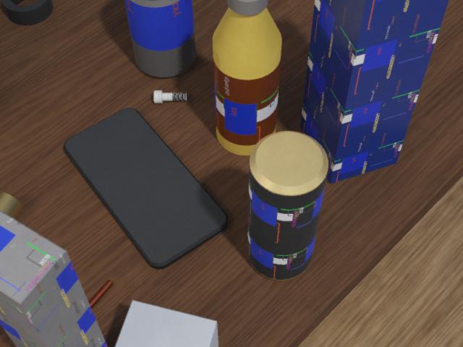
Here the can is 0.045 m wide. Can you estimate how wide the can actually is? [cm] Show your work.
Real size = 4.5 cm (from the question)
Answer: 4.5 cm
